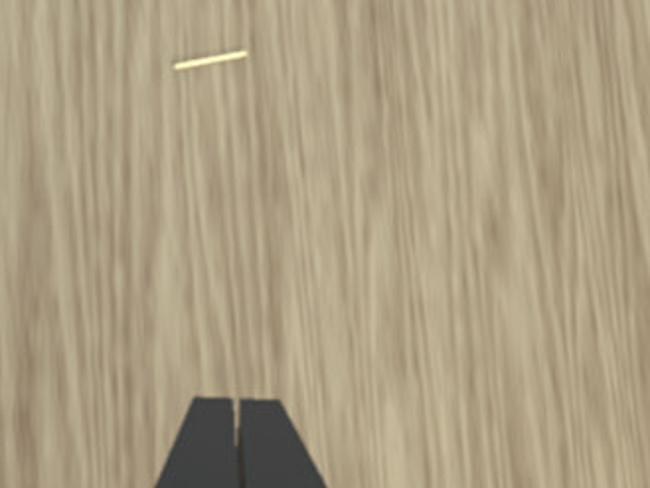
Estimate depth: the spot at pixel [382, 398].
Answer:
It's 15.7in away.
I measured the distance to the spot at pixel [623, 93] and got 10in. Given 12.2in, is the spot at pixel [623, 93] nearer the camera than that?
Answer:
yes
